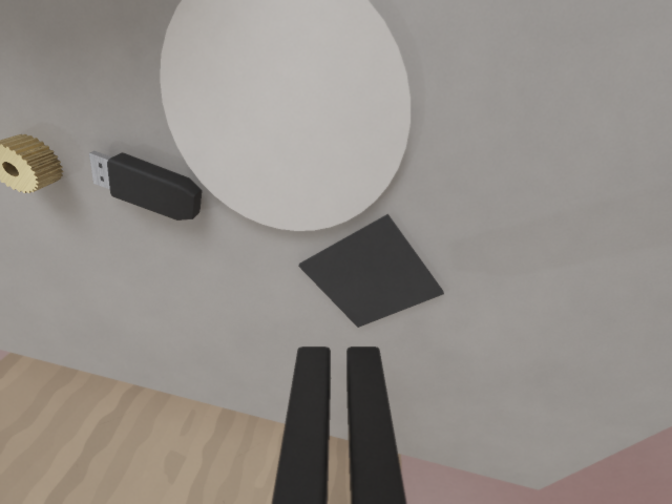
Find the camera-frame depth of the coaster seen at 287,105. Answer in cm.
10 cm
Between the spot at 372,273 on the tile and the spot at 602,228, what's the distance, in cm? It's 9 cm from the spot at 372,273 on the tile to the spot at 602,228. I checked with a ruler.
9 cm
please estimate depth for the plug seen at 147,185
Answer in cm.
12 cm
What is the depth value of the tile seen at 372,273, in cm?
14 cm
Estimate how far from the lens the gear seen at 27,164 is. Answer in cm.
12 cm
